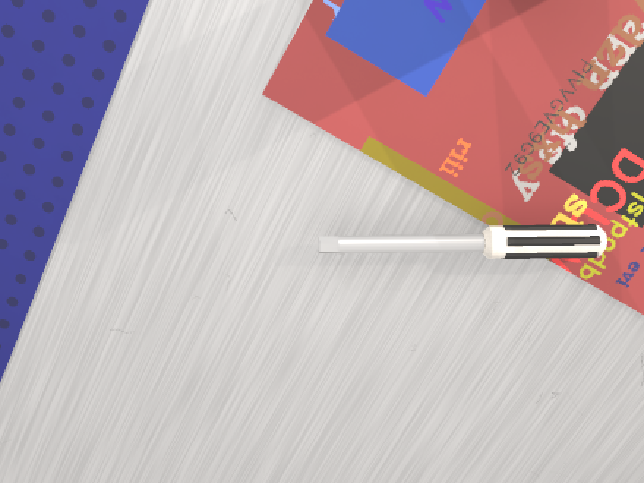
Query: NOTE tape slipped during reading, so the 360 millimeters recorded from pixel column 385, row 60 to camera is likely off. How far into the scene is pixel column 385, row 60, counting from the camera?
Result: 306 millimeters
